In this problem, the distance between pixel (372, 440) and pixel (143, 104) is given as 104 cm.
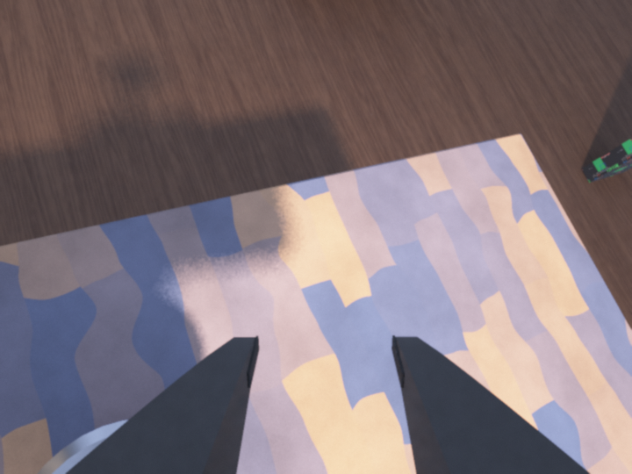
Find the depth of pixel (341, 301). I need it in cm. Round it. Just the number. 28
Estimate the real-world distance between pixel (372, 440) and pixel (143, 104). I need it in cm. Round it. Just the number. 104
